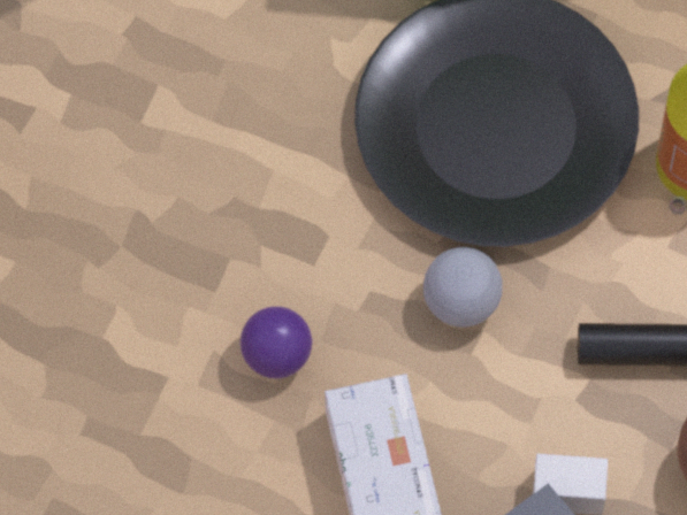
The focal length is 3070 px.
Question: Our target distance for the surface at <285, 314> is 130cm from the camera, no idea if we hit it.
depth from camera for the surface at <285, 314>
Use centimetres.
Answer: 180 cm.

